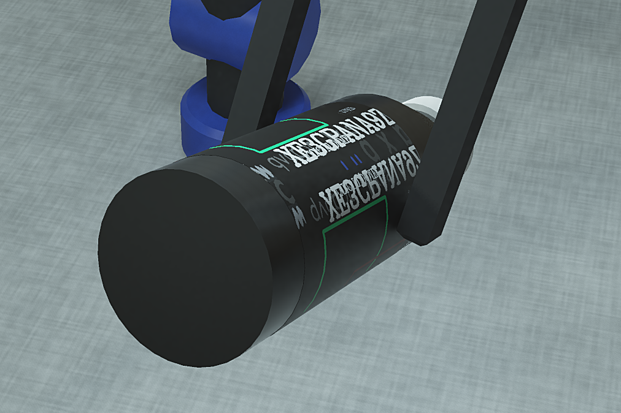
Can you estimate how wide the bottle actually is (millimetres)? 45mm
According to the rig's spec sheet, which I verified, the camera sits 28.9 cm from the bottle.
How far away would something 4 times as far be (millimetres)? 1156mm
